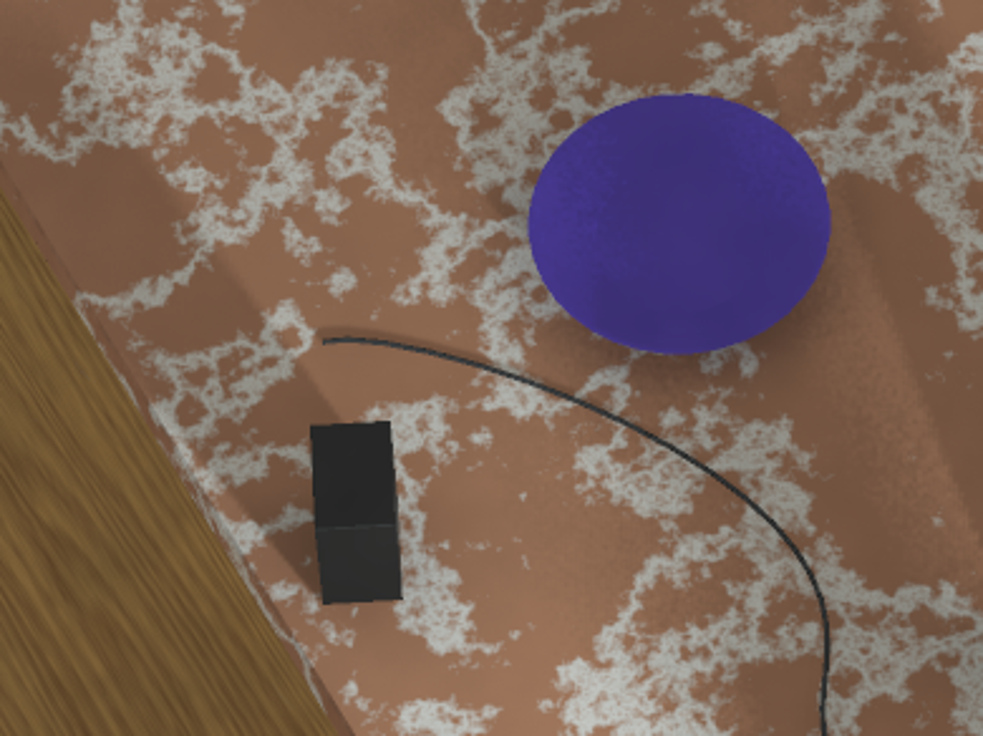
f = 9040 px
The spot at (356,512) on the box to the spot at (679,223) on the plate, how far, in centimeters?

In the real scene, the spot at (356,512) on the box and the spot at (679,223) on the plate are separated by 29 centimetres, point to point.

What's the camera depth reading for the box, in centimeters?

The camera sees the box at a depth of 471 centimetres.

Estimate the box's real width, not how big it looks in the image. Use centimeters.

The box measures 4 centimetres across.

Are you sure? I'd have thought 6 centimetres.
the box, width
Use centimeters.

The box has a width of 4 centimetres.

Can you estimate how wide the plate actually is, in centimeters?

Measured across, the plate comes to 16 centimetres.

